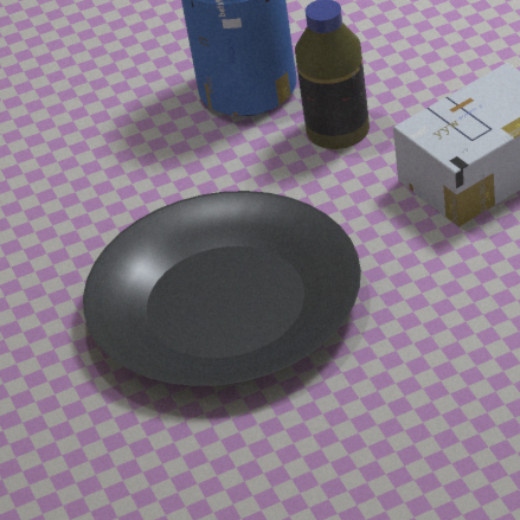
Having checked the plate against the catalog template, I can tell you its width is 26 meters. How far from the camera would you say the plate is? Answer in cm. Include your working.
26 meters can't be right, so I'll go by the picture.
Physical size ≈ 21.8 cm
Edge pixels: (83, 311), (359, 265)
Size in the image = √((359 - 83)² + (311 - 265)²) = 280 px
Focal length ≈ 1920 px
Depth = focal length × physical size / size in the image = 1920 × 21.8 / 280 = 149.5 cm
